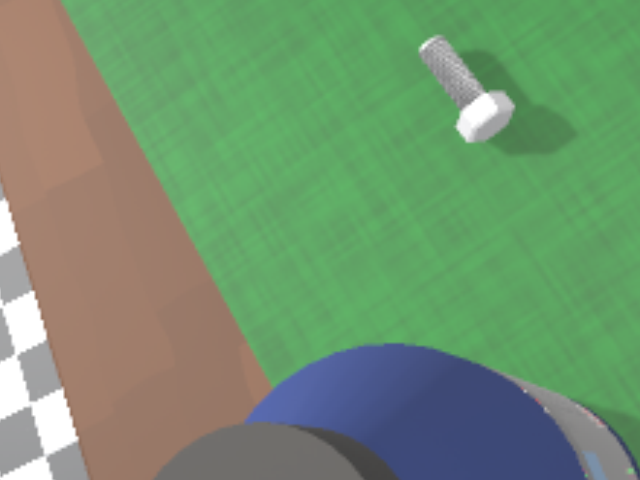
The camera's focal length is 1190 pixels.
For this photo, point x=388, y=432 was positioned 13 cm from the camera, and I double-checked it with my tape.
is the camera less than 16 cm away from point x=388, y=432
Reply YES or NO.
YES.

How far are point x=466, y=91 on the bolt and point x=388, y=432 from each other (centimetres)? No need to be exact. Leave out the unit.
13

